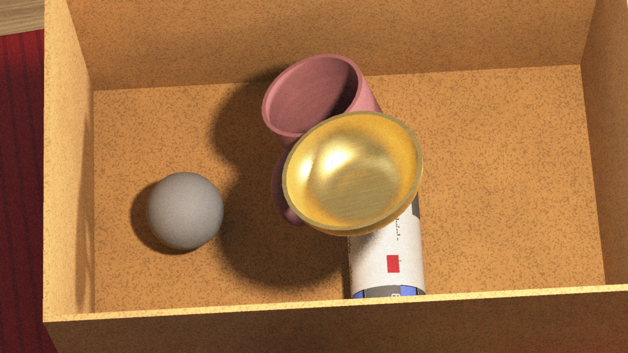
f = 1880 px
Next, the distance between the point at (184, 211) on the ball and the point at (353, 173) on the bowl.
approx 15.1cm
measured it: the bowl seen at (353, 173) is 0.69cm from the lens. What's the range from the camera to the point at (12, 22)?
Maybe 228.2cm.
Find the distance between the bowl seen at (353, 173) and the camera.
0.69cm can't be right. It looks like about 124.5cm.
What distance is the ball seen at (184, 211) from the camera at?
The ball seen at (184, 211) sits about 133.5cm away.
